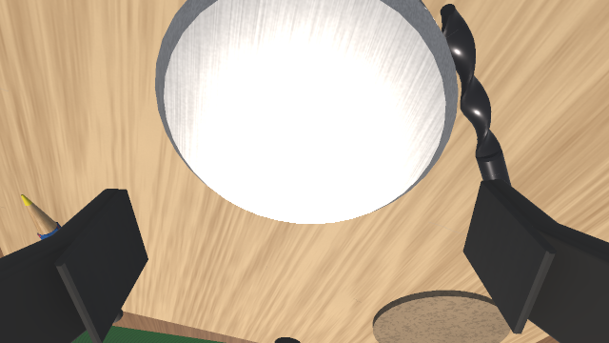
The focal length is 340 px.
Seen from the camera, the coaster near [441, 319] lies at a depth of 21.5 cm.
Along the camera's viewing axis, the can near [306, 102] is 9 cm out.
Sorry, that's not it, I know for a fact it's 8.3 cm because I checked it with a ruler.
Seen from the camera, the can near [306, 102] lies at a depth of 8.3 cm.
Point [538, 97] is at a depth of 11.1 cm.
